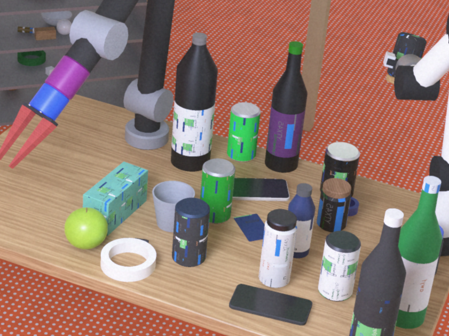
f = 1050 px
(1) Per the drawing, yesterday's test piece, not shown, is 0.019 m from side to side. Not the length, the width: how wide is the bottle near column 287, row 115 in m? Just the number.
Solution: 0.07
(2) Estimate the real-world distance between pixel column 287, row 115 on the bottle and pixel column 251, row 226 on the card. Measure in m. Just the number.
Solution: 0.27
